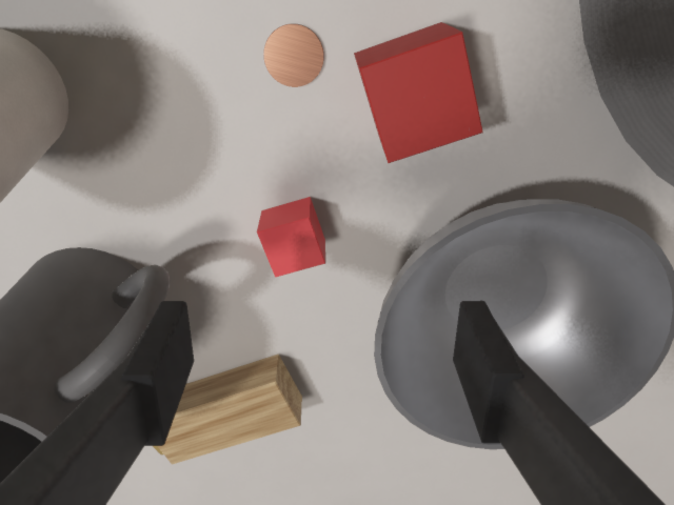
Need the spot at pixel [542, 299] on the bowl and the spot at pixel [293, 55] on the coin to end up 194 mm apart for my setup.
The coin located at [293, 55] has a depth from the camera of 215 mm.
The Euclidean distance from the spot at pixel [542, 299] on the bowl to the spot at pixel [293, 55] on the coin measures 170 mm.
